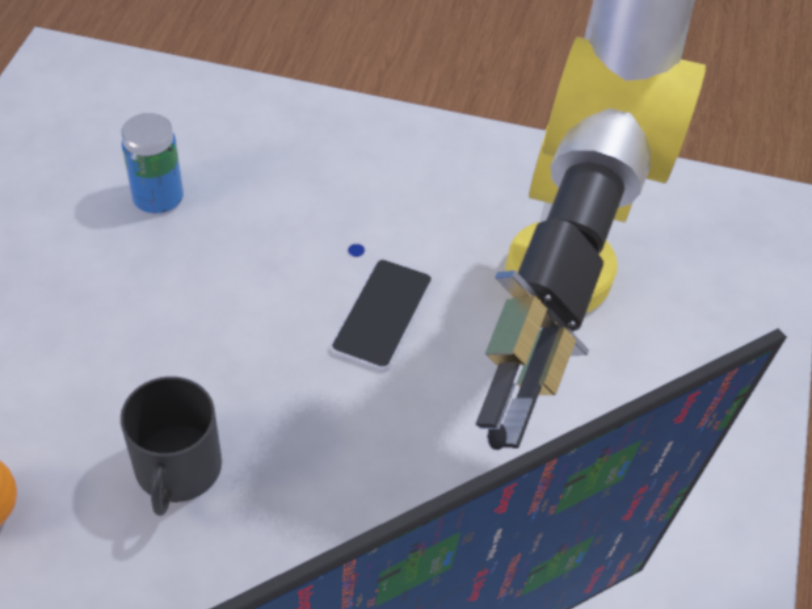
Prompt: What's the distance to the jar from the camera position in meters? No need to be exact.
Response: 1.21 m

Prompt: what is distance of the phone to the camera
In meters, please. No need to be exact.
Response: 1.18 m

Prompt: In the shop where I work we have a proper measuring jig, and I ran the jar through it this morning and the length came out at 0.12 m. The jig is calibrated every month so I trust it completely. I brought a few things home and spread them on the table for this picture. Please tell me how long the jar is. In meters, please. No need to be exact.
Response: 0.12 m

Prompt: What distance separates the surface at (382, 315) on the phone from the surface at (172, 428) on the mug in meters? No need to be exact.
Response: 0.27 m

